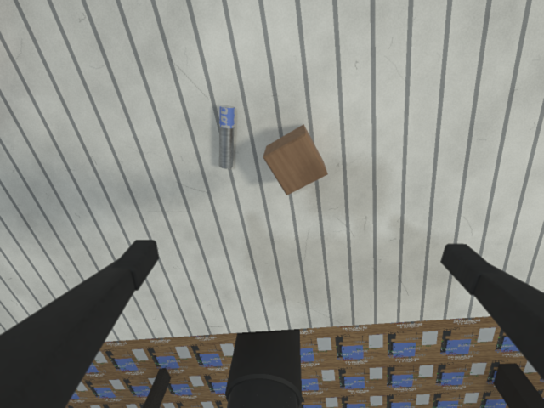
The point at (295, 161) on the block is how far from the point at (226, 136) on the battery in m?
0.054
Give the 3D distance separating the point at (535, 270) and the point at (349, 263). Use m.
0.161
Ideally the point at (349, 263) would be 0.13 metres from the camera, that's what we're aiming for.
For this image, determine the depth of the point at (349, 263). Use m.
0.252
